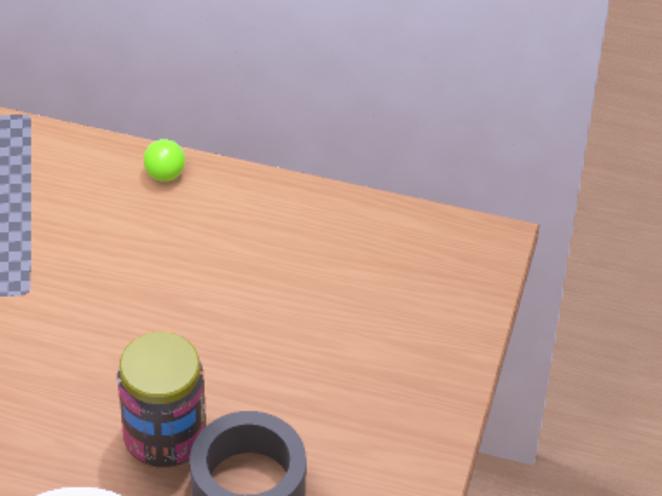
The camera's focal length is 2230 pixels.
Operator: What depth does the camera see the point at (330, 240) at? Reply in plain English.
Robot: Around 2.24 metres.
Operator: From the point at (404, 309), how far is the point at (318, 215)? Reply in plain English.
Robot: roughly 0.15 metres
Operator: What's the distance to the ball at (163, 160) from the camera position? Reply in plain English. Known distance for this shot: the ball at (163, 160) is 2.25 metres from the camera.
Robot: It's 2.25 metres.
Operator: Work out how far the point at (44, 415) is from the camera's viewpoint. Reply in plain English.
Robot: The camera is 2.1 metres from the point at (44, 415).
